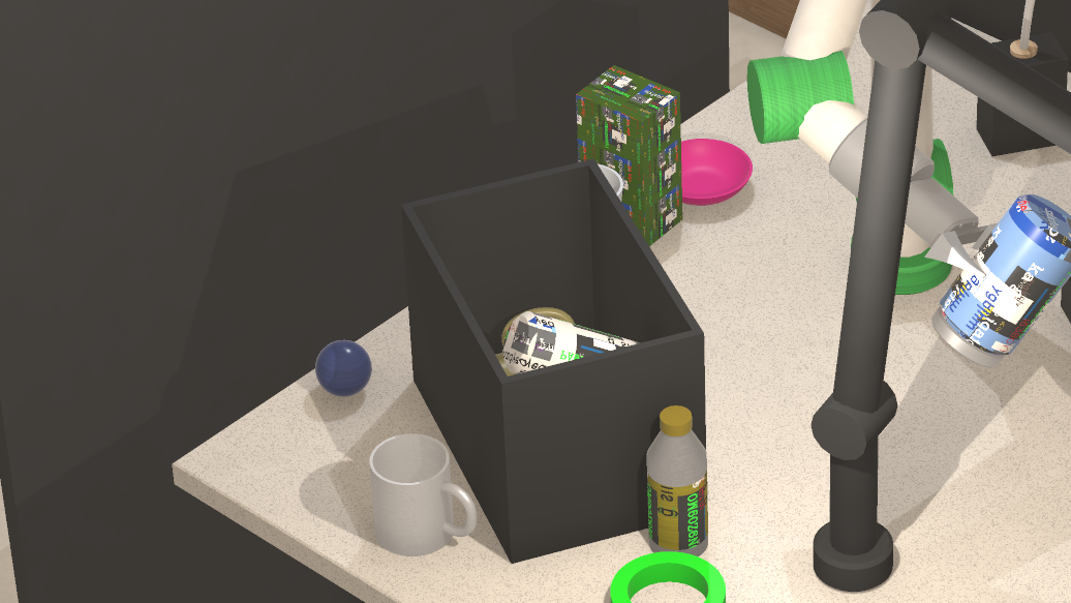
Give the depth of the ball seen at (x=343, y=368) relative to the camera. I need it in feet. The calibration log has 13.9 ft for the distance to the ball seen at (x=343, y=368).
13.9 ft.
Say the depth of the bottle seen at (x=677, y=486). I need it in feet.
13.1 ft.
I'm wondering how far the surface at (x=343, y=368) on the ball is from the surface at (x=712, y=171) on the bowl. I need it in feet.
1.7 ft.
